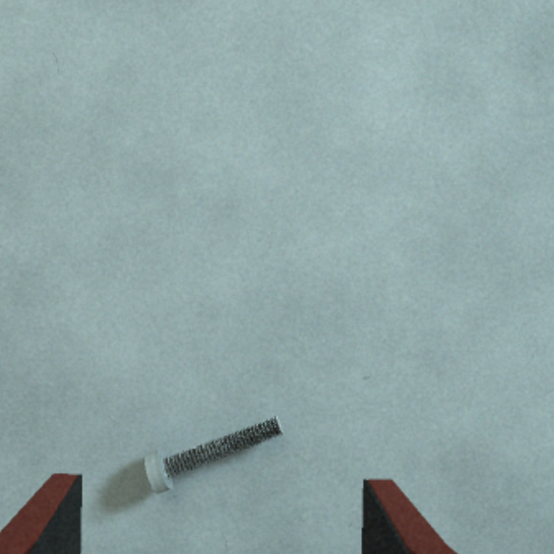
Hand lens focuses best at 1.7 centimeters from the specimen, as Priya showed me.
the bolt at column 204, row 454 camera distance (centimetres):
16.6
